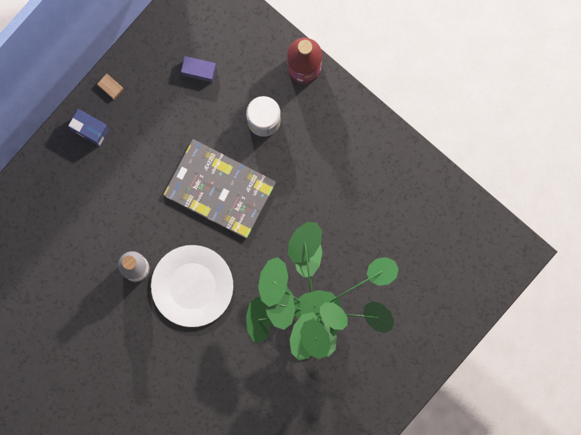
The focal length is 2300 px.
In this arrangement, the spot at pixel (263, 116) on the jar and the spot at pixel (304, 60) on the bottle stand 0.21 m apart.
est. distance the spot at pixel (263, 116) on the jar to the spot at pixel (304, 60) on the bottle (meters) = 0.21
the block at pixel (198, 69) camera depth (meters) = 6.61
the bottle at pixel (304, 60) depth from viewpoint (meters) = 6.38
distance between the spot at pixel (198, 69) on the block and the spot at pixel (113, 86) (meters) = 0.25
